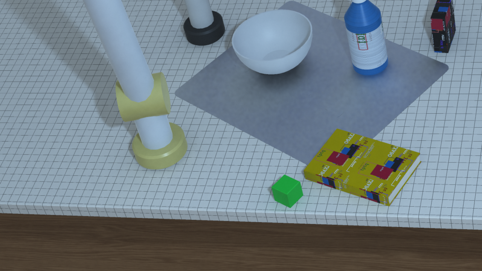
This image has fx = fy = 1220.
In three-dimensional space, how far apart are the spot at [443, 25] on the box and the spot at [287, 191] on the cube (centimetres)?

approx. 48 centimeters

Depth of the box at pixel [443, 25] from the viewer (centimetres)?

approx. 234 centimeters

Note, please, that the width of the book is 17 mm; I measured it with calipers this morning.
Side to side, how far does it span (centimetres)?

About 17 centimeters, going by the photo. Is 17 mm a typo?

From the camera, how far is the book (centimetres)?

approx. 217 centimeters

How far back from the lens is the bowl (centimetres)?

approx. 250 centimeters

